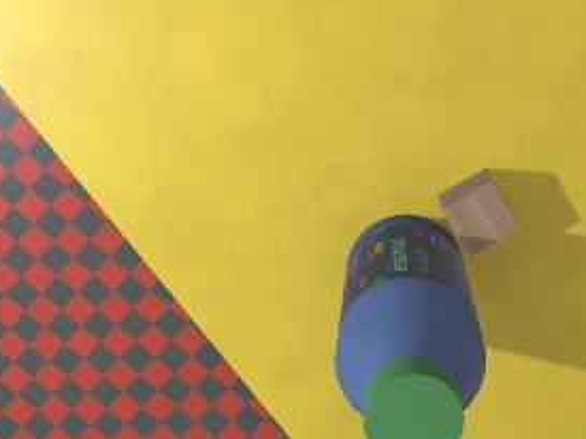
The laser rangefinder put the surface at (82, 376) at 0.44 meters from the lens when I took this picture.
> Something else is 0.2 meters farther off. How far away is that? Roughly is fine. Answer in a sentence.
That comes to 0.64 meters.
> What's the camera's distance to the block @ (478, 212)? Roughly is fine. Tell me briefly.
0.38 meters from the camera.
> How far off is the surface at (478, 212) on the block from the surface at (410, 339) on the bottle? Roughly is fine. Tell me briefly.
0.1 meters
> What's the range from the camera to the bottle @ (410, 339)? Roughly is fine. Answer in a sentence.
The camera is 0.3 meters from the bottle @ (410, 339).
